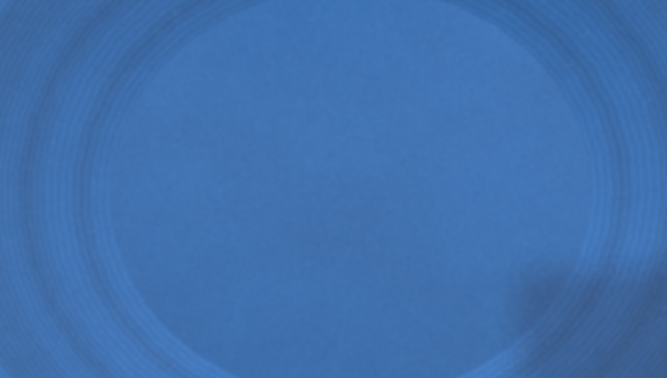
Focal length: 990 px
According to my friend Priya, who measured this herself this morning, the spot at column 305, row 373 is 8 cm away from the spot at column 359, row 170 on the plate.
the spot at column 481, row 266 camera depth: 32 cm
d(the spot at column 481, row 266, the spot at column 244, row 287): 8 cm
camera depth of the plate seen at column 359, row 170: 30 cm
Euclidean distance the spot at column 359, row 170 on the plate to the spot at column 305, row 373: 8 cm
